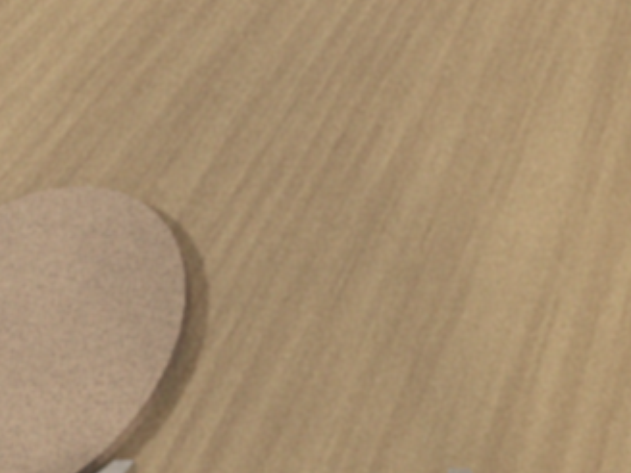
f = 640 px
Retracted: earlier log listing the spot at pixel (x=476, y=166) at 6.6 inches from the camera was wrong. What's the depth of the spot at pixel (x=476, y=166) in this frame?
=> approximately 7.1 inches
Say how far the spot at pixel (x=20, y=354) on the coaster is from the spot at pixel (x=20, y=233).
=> approximately 1.7 inches
